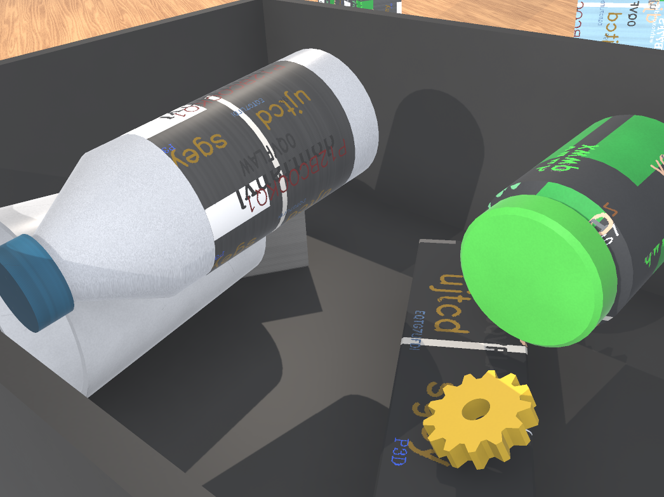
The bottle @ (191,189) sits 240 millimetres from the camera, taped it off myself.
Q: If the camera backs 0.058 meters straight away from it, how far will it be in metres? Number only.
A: 0.298
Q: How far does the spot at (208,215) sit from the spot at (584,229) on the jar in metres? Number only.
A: 0.125
